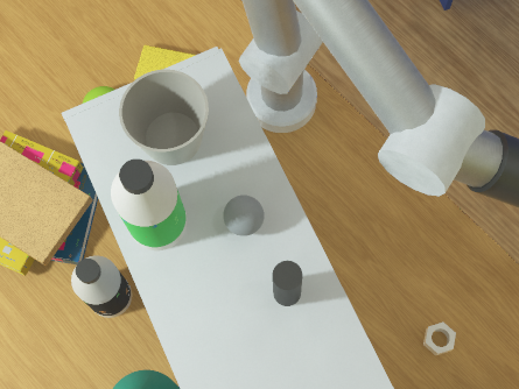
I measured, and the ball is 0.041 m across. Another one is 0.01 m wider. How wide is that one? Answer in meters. 0.051 m
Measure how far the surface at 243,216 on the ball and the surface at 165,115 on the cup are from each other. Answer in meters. 0.161 m
